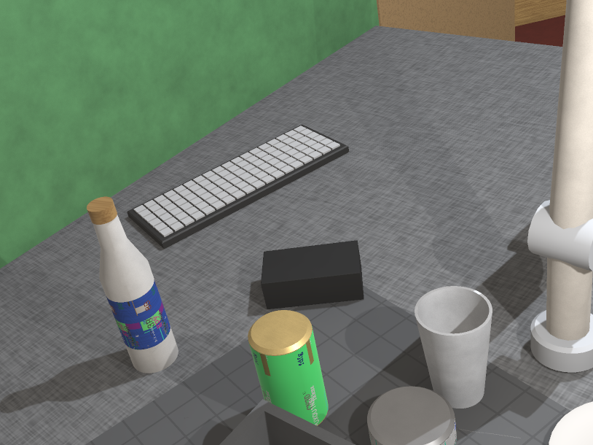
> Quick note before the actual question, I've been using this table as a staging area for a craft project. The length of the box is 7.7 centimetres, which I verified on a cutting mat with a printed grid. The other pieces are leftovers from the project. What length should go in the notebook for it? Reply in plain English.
7.7 centimetres, as you mentioned.
